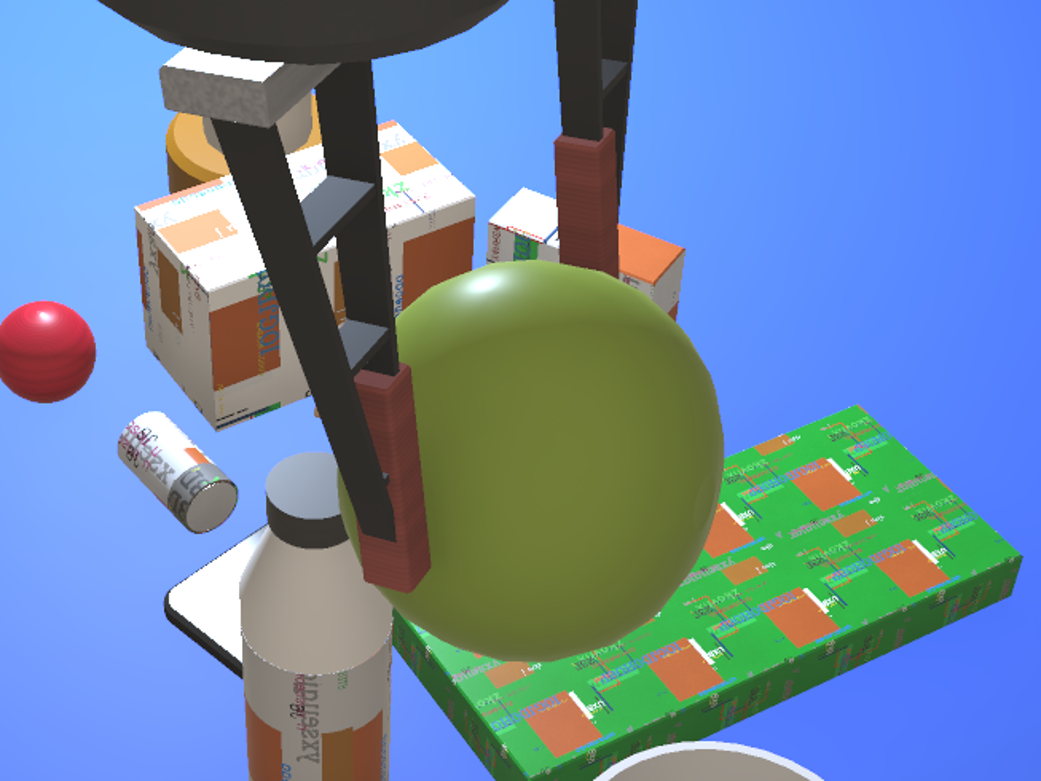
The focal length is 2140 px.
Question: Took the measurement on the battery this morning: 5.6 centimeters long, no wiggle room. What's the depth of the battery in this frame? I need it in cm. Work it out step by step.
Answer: True span ~ 5.6 cm (from the question)
Endpoints: (128, 424), (224, 520)
Apparent span = sqrt((224 - 128)**2 + (520 - 424)**2) = 136 px
Depth = focal length * true span / apparent span = 2140 * 5.6 / 136 = 88.1 cm
